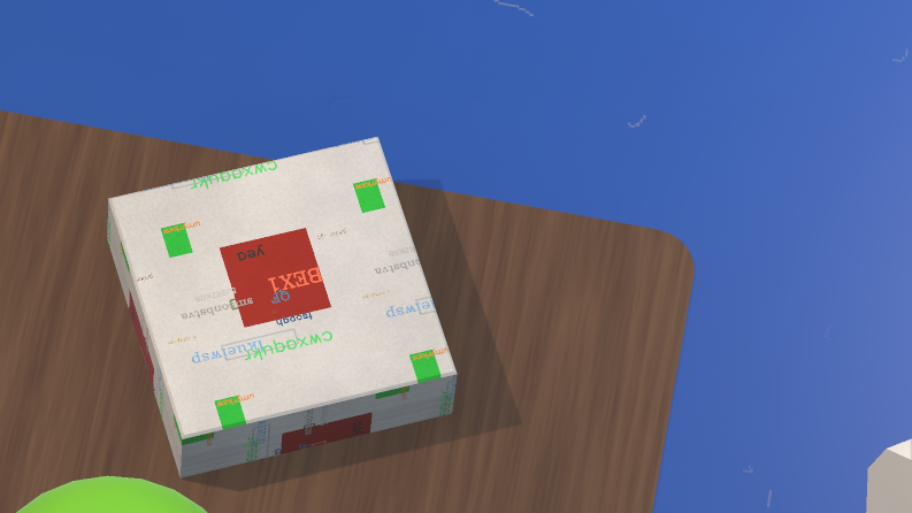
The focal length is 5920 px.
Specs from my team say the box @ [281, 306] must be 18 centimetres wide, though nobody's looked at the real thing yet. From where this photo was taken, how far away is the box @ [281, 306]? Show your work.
Real span ≈ 8.4 cm
Edges: (138, 339), (422, 272)
Span in pixels = √((422 − 138)² + (339 − 272)²) = 292 px
Depth = focal length × real span ÷ span in pixels = 5920 × 8.4 ÷ 292 = 170.3 cm
